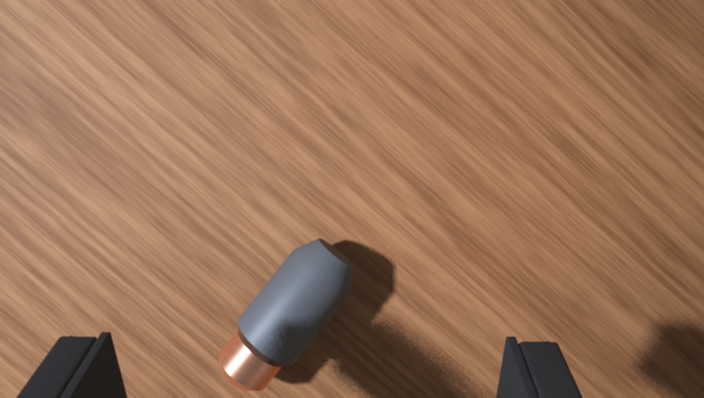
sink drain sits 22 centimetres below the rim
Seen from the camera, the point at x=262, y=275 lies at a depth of 16.9 centimetres.
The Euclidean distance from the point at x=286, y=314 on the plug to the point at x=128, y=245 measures 5.7 centimetres.
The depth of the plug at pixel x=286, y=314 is 14.9 centimetres.
